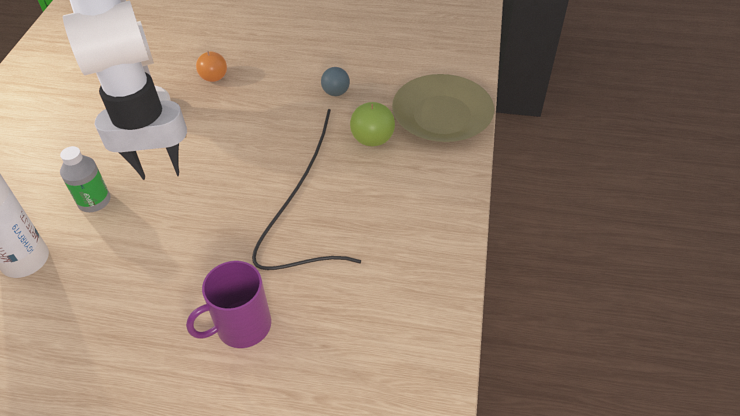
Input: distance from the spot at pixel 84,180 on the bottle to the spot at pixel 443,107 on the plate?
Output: approx 655 mm
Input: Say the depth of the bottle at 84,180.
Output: Estimated at 1077 mm.
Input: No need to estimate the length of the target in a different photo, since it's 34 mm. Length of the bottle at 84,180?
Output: It comes to about 121 mm.
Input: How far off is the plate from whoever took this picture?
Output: Looks like 1284 mm.
